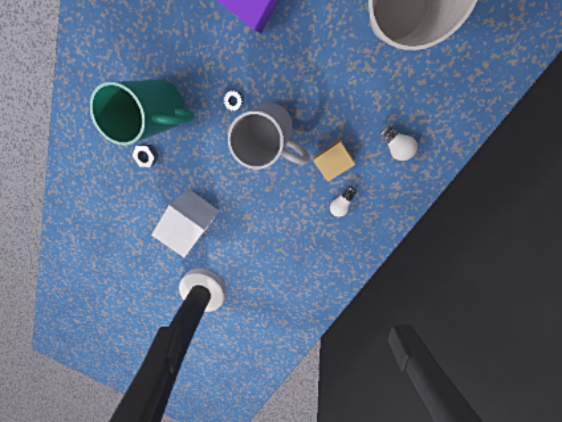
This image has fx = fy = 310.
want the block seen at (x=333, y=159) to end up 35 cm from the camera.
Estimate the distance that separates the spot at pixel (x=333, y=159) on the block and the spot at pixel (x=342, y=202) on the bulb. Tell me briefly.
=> It's about 6.5 cm.
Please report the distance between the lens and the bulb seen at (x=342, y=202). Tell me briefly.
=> It's about 45.9 cm away.
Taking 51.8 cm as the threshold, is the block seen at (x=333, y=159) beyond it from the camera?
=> no
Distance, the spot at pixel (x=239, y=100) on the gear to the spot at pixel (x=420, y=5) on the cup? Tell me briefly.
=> About 23.6 cm, straight-line.
